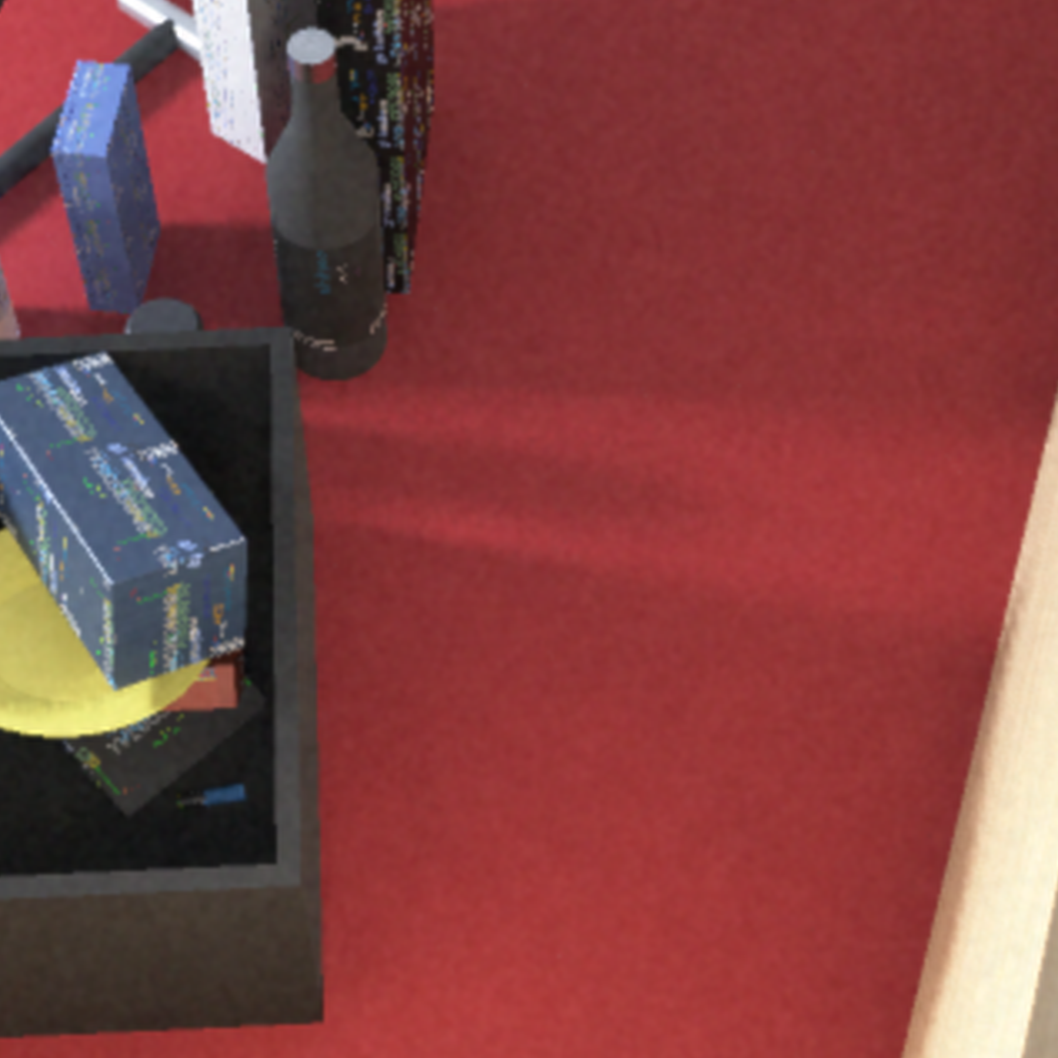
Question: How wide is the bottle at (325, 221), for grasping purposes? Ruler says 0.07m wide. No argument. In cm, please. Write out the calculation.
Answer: True size = 7.0 cm, as given
No estimate is needed, so the answer is 7.0 cm.
